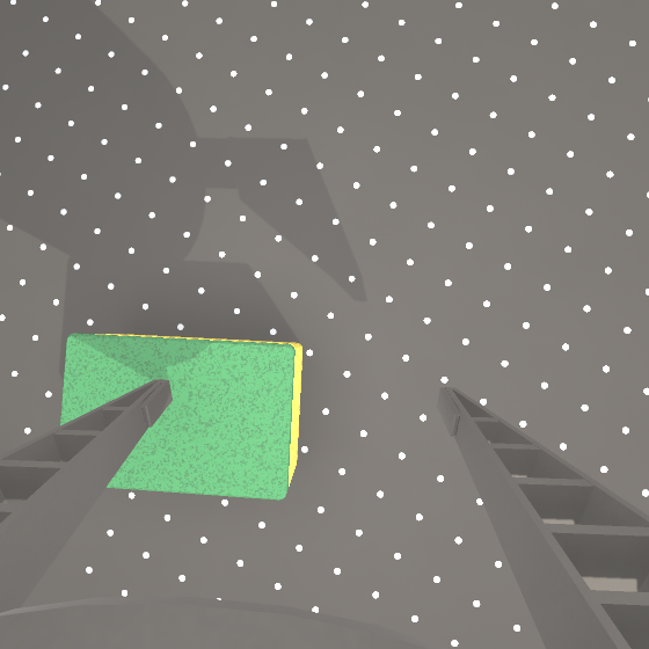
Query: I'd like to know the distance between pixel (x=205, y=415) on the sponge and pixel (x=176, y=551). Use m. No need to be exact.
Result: 0.08 m
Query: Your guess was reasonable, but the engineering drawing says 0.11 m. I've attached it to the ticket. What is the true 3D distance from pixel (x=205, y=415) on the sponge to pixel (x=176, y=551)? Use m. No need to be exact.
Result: 0.11 m
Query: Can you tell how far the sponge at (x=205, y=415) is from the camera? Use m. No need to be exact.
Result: 0.17 m
